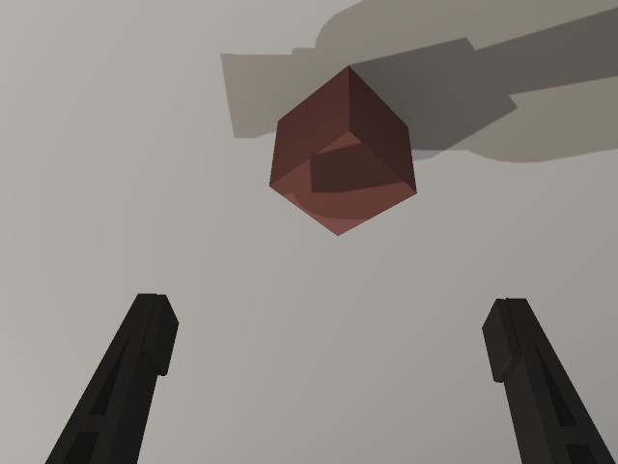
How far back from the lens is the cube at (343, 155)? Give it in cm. ~12.4 cm
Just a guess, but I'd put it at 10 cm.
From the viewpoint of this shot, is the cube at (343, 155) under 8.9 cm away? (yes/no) No
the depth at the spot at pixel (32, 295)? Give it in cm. ~24.4 cm
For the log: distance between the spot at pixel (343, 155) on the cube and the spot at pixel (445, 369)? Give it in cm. ~20.8 cm
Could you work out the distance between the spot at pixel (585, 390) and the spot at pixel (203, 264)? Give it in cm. ~25.2 cm
